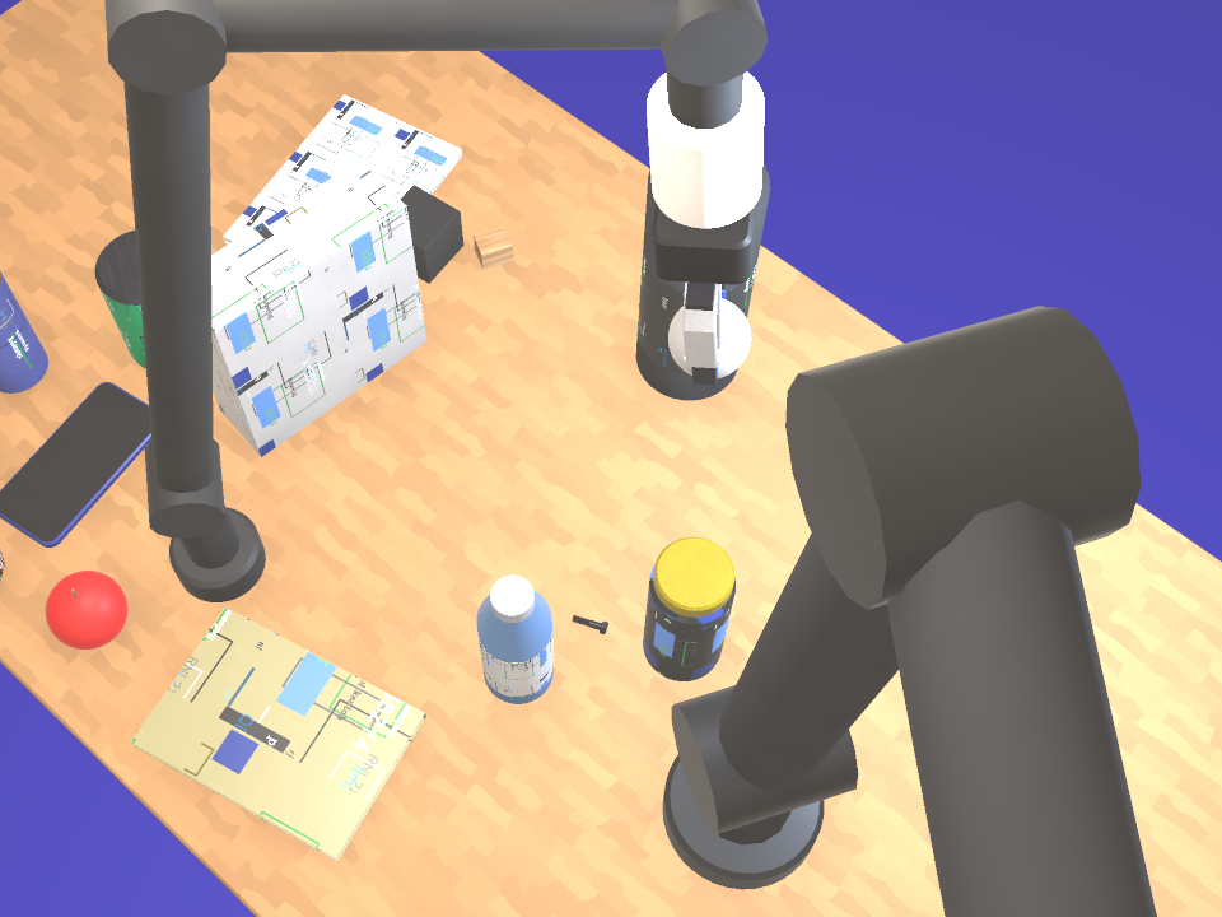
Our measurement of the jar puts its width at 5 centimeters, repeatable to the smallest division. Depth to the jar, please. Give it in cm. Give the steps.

True span = 5.0 cm, as given
Opposite edges: (646, 604), (730, 614)
Span in pixels = √((730 - 646)² + (614 - 604)²) = 85 px
Focal length ≈ 1540 px
Distance from the camera = focal length · true span / span in pixels = 1540 · 5.0 / 85 = 90.6 cm
